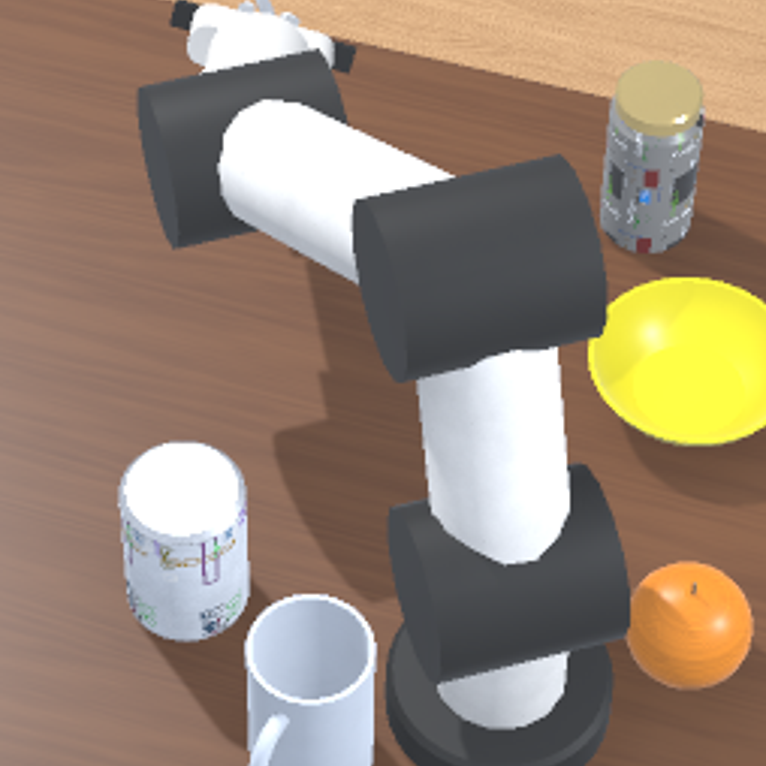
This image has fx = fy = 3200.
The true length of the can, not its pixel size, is 12 cm.
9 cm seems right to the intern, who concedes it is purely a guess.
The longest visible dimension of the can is 12 cm.
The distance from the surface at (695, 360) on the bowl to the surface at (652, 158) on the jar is 13 cm.
